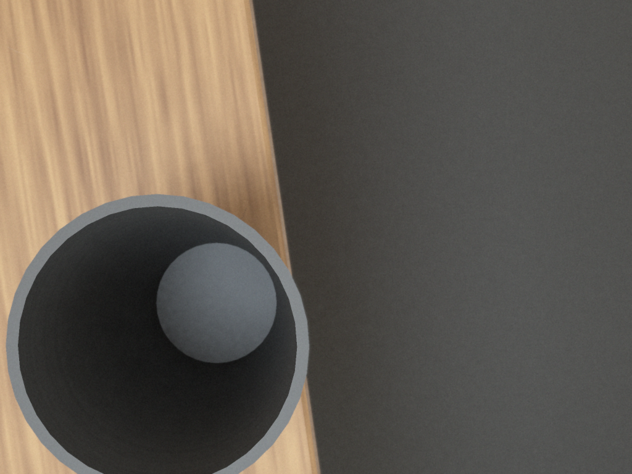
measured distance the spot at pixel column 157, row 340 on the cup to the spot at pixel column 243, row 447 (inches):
3.9
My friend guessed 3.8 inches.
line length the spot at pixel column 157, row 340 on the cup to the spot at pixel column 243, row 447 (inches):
3.9
